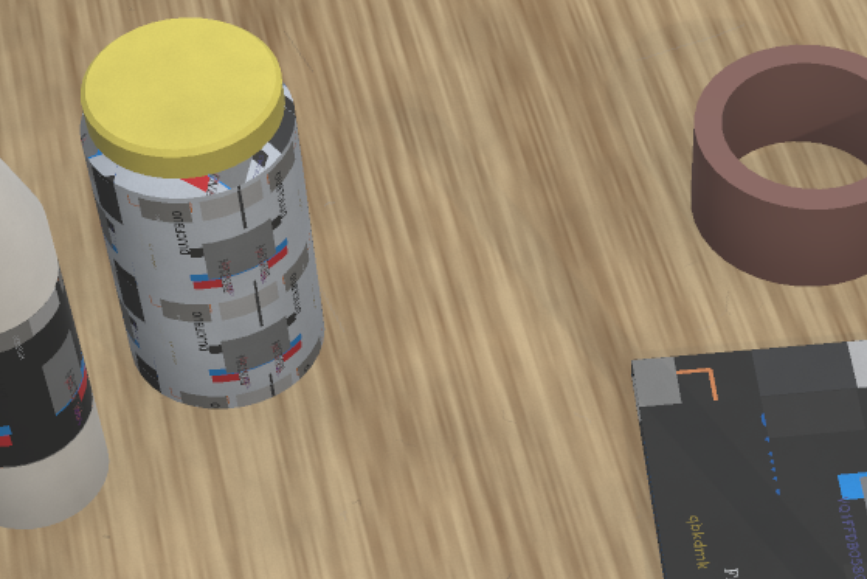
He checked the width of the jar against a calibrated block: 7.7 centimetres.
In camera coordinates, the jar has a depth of 88.1 centimetres.
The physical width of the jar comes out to 7.7 centimetres.
